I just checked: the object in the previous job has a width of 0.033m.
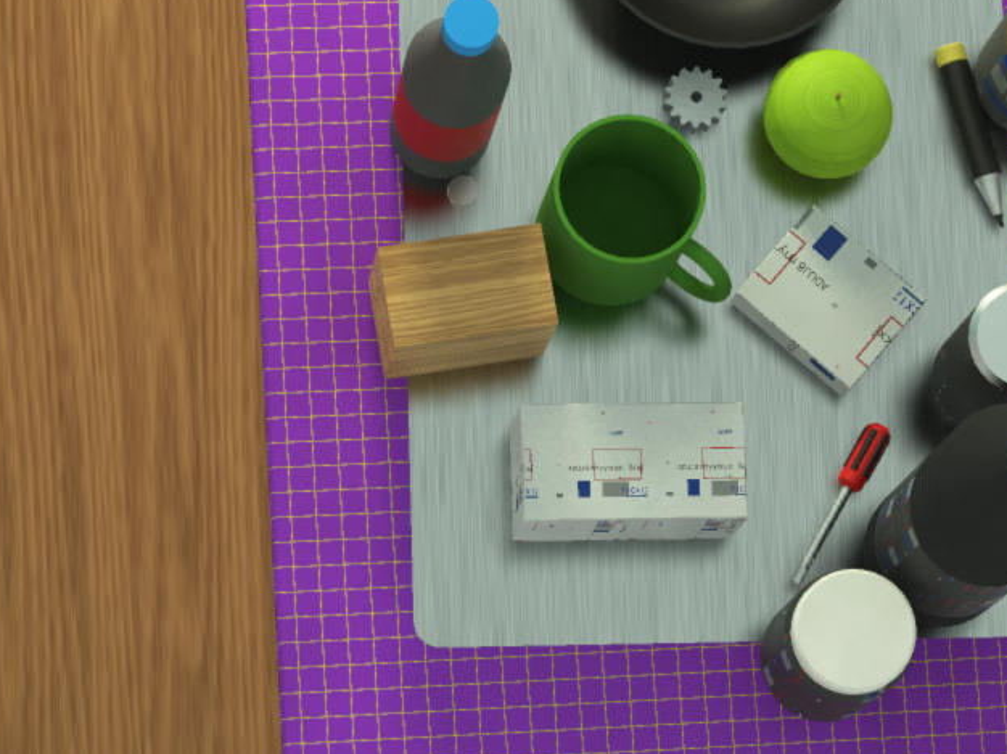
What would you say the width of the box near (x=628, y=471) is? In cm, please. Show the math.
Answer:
Distance from the camera ≈ 254.5 cm
Endpoints: (627, 404), (629, 539)
Apparent size = sqrt((629 - 627)^2 + (539 - 404)^2) = 135 px
Focal length ≈ 4470 px
Actual size = distance from the camera * apparent size / focal length = 254.5 * 135 / 4470 = 7.7 cm
